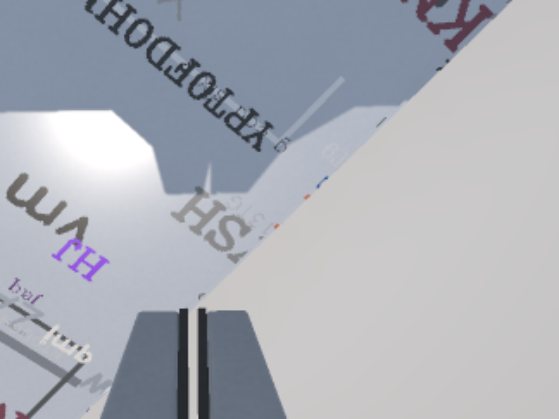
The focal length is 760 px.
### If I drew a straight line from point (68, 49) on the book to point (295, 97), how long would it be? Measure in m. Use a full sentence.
Measured point to point, point (68, 49) on the book and point (295, 97) are 0.032m apart.

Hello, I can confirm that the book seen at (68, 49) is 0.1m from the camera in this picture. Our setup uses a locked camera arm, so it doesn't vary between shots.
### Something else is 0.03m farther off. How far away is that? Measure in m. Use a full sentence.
That comes to 0.13m.

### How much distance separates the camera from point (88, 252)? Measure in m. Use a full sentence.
The depth of point (88, 252) is 0.115m.

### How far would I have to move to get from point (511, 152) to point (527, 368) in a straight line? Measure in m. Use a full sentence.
Measured point to point, point (511, 152) and point (527, 368) are 0.053m apart.

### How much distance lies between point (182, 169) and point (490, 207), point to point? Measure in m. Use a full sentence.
The Euclidean distance from point (182, 169) to point (490, 207) measures 0.069m.

